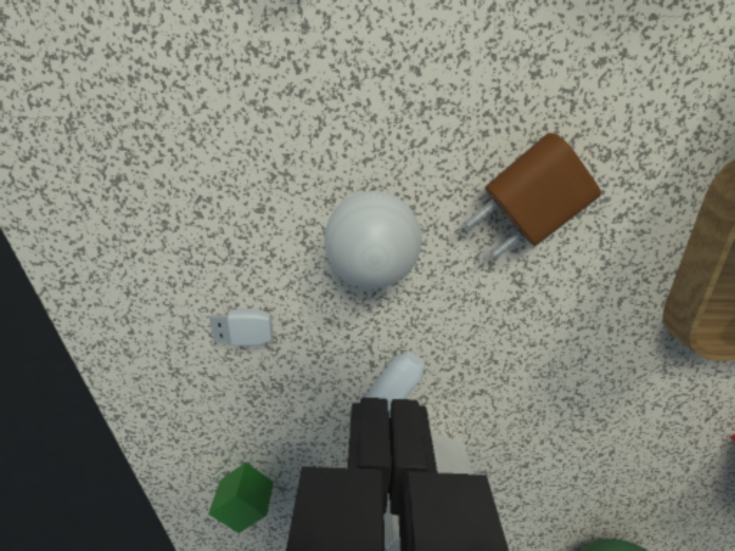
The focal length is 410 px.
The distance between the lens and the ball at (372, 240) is 15 cm.
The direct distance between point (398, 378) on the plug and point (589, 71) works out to 15.7 cm.
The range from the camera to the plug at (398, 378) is 20.7 cm.
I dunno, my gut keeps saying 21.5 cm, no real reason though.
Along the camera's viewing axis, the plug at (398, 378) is 20.7 cm out.
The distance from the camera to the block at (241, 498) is 22.8 cm.
